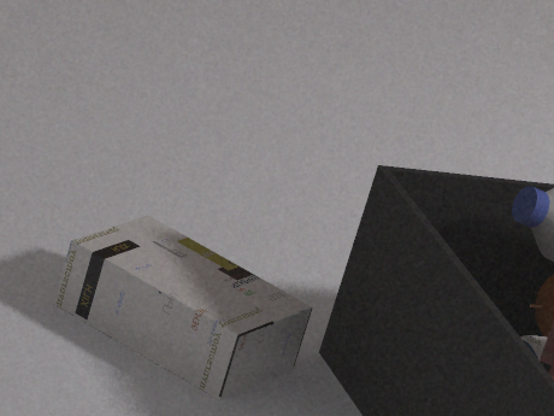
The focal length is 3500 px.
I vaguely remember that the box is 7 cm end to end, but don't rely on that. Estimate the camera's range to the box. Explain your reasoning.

Physical size ~ 19.8 cm
Endpoints: (70, 243), (292, 368)
Size in pixels = sqrt((292 - 70)**2 + (368 - 243)**2) = 255 px
Depth = focal length * physical size / size in pixels = 3500 * 19.8 / 255 = 271.8 cm
